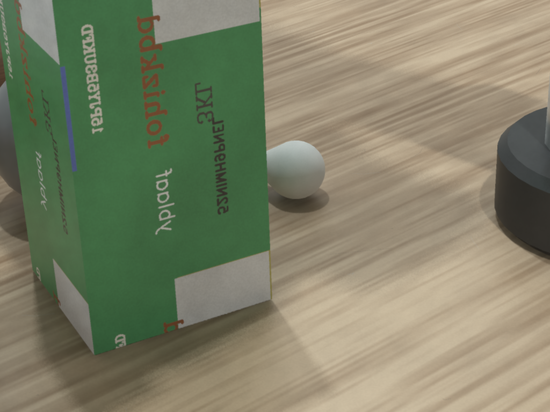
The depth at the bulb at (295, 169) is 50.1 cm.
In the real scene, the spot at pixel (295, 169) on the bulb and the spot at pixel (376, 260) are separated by 5.2 cm, point to point.
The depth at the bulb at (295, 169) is 50.1 cm.
